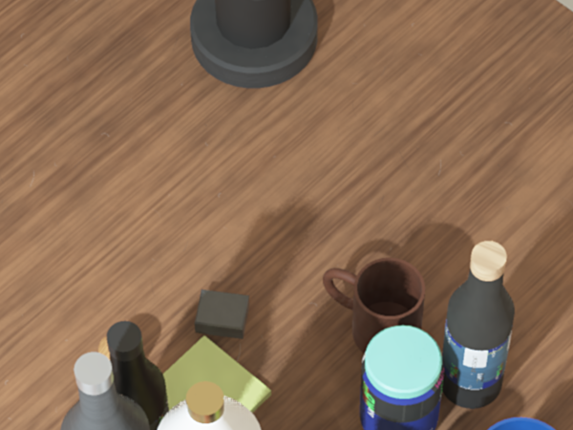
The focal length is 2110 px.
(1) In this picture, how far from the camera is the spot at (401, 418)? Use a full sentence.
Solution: Along the camera's viewing axis, the spot at (401, 418) is 191 centimetres out.
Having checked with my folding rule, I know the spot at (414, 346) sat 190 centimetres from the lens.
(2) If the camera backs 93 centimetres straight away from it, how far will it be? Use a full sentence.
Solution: That comes to 283 centimetres.
